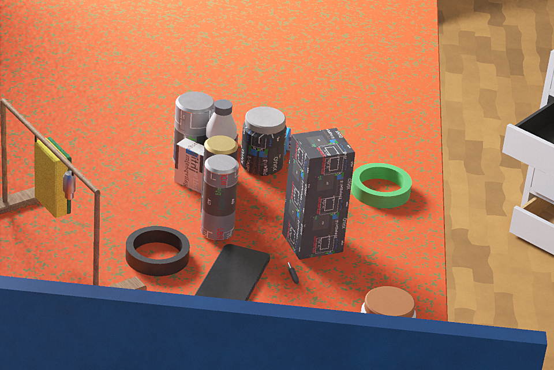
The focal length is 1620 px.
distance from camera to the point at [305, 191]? 2.46 m or so.
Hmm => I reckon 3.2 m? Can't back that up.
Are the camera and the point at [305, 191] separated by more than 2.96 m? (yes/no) No.
